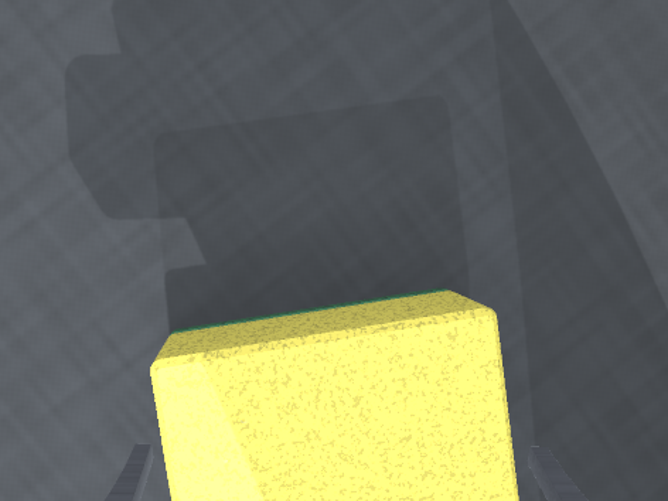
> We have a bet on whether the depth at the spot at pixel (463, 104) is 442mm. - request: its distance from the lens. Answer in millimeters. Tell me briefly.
201mm, roughly.
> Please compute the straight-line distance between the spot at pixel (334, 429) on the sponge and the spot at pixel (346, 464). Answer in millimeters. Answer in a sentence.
My estimate is 11mm.
